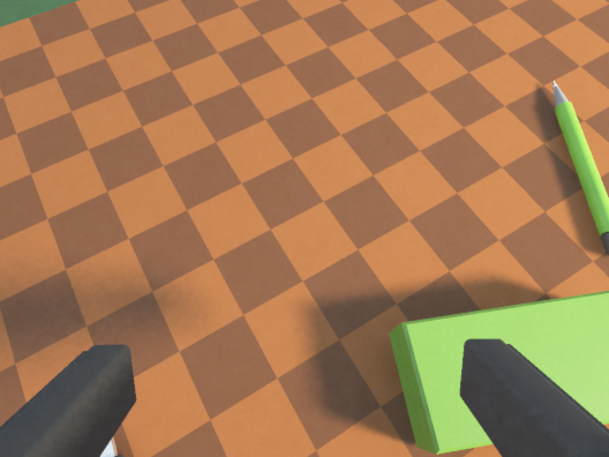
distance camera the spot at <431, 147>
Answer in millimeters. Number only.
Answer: 213
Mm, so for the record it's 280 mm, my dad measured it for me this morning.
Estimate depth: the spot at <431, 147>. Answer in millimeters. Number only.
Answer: 280
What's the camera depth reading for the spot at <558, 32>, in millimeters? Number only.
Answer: 336
